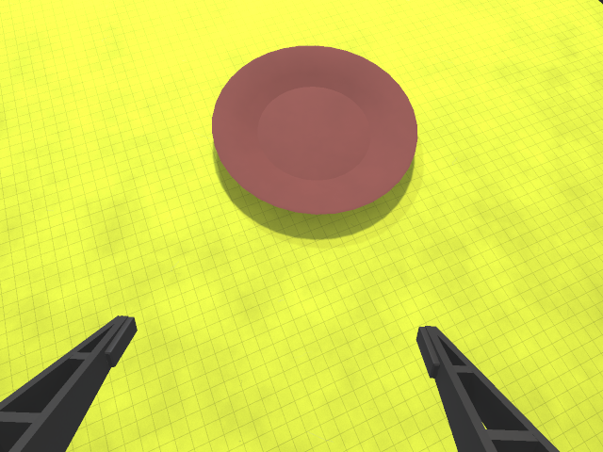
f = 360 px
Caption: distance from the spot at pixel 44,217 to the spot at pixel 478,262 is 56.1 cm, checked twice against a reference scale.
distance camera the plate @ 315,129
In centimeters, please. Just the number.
52.1
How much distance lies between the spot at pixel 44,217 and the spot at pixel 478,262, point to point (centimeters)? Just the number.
56.1
